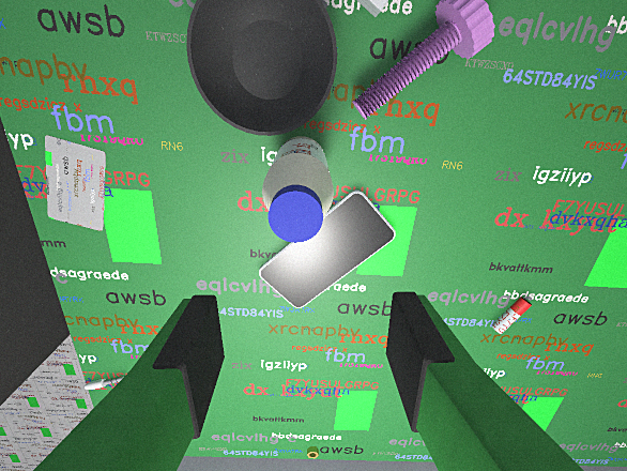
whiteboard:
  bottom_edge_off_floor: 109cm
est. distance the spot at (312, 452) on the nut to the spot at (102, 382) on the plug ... 32cm
